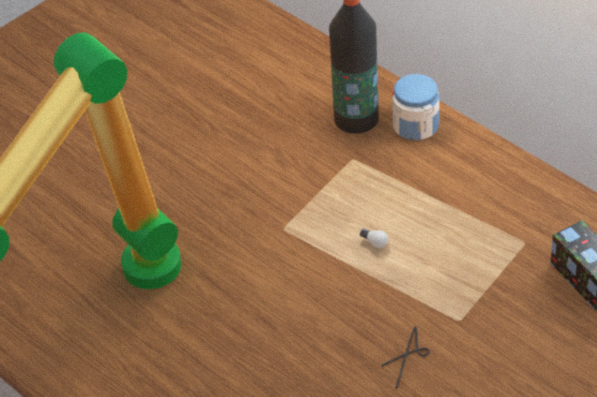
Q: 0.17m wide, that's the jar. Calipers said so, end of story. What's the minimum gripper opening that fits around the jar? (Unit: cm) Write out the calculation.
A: Actual size ≈ 17.0 cm (as stated)
So the width is 17.0 cm.
